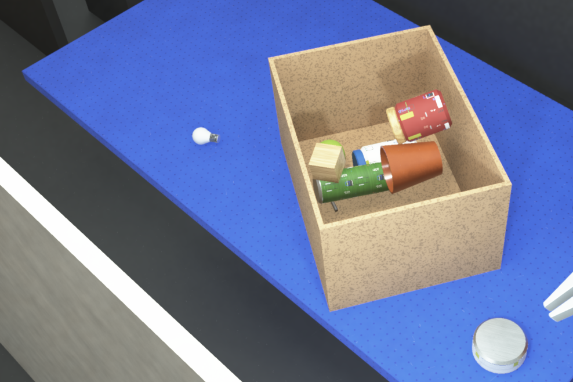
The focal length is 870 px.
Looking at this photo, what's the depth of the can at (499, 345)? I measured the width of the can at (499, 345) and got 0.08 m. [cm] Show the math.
Real span: about 8.0 cm (given)
Endpoints: (472, 345), (527, 345)
Apparent span = 527 - 472 = 55 px
Depth = focal length * real span / apparent span = 870 * 8.0 / 55 = 126.5 cm
